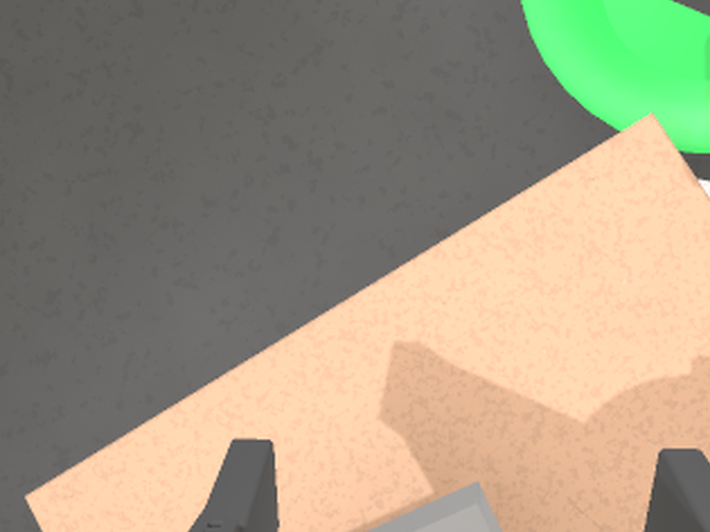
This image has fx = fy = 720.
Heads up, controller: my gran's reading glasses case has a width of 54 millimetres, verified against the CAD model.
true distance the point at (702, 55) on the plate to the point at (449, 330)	157 millimetres
